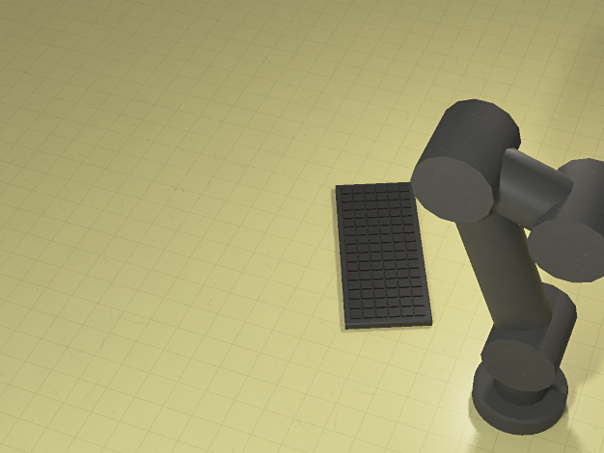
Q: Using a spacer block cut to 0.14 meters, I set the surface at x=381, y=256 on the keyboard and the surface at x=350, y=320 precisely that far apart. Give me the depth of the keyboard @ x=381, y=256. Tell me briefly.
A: That's 1.81 meters.
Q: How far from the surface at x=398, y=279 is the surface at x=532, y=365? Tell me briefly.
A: 0.35 meters
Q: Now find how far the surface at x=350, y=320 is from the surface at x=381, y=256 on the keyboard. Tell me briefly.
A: I get 0.14 meters.
